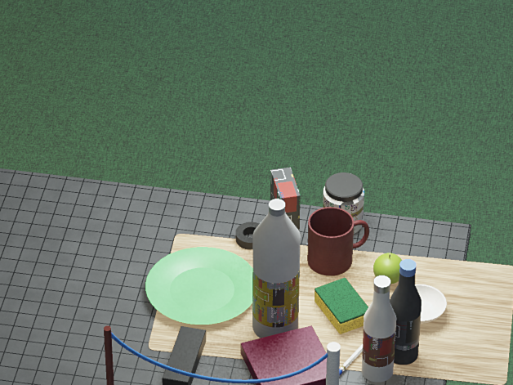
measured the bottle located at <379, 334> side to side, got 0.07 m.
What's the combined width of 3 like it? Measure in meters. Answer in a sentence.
That comes to 0.21 m.

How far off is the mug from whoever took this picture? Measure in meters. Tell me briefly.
5.46 m.

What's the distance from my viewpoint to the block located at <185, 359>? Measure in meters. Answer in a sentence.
The depth is 5.27 m.

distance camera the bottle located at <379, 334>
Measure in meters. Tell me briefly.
Depth: 5.18 m.

